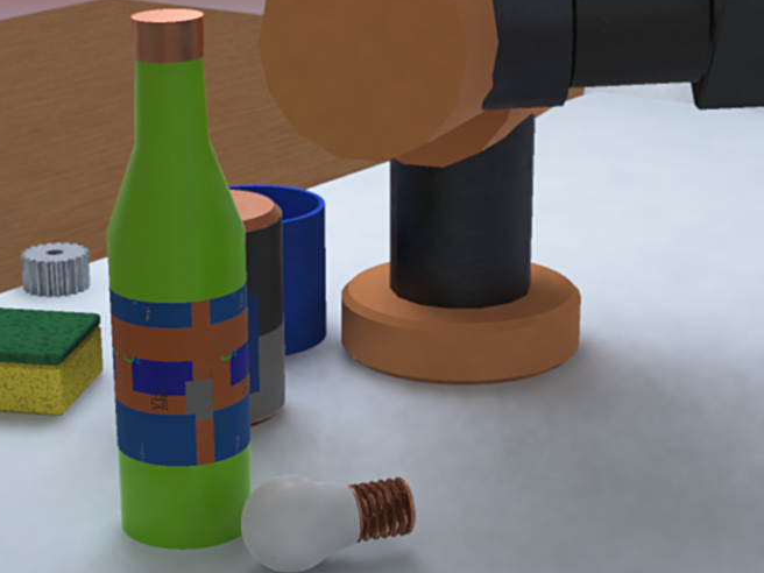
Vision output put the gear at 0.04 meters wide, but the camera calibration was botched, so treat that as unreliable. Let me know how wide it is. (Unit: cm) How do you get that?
Depth ~ 118.5 cm
Edges: (22, 272), (88, 267)
Size in the image = sqrt((88 - 22)**2 + (272 - 267)**2) = 66 px
Focal length ~ 1890 px
True size = depth * size in the image / focal length = 118.5 * 66 / 1890 = 4.1 cm
